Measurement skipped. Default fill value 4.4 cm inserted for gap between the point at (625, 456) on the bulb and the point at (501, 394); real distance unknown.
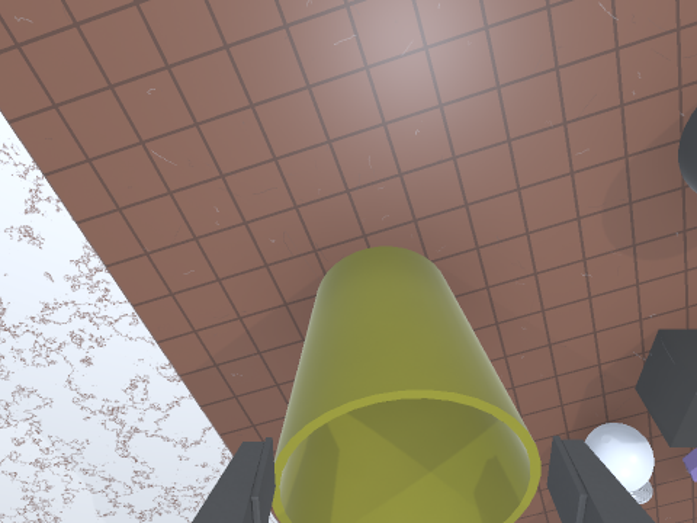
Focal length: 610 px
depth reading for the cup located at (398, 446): 22.8 cm.
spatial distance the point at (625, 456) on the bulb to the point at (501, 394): 14 cm.
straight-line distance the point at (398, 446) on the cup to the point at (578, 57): 15.1 cm.
